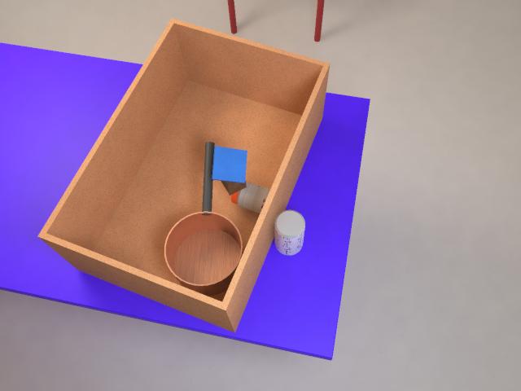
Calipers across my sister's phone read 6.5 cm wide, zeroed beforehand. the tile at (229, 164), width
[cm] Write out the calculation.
Distance from the camera ≈ 114.0 cm
Opposite edges: (213, 163), (246, 166)
Span in the image = √((246 - 213)² + (166 - 163)²) = 33 px
Focal length ≈ 510 px
Physical span = distance from the camera · span in the image / focal length = 114.0 · 33 / 510 = 7.4 cm
